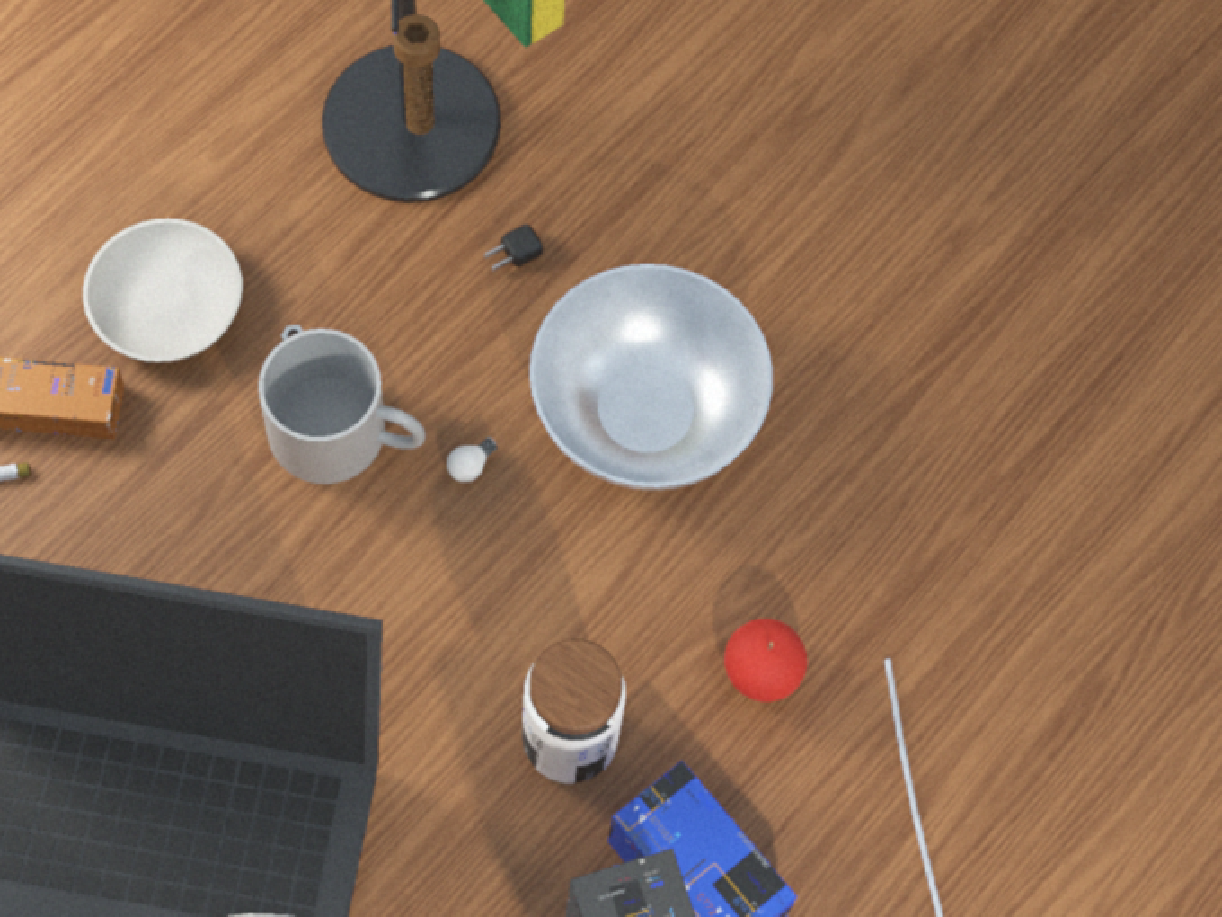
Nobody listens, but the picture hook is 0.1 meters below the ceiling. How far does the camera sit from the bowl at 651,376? 1.95 meters
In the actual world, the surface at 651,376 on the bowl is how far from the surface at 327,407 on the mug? 0.25 meters
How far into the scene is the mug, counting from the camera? 1.93 meters
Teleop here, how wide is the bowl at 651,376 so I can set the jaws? 0.18 meters
